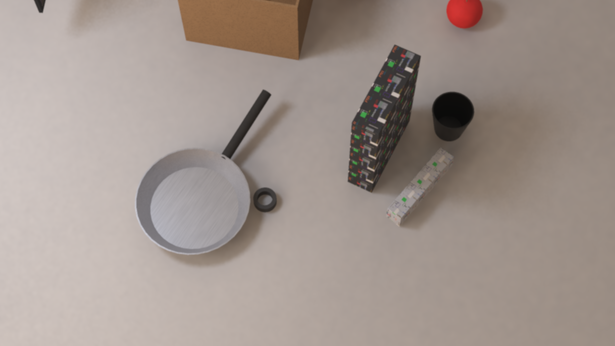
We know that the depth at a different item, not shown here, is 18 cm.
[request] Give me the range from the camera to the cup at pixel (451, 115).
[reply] 245 cm
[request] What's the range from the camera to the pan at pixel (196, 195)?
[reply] 238 cm
